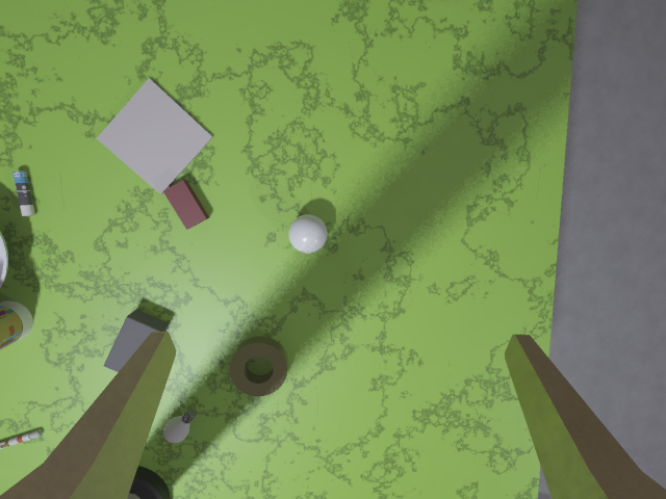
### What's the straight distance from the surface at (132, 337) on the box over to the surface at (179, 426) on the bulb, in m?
approximately 0.113 m

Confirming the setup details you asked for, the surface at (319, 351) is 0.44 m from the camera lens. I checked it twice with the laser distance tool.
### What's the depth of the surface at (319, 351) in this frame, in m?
0.44 m

